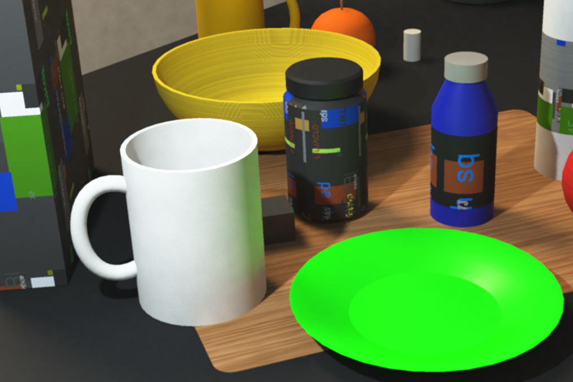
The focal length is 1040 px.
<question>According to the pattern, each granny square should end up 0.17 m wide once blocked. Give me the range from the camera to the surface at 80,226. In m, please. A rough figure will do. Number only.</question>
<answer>0.65</answer>
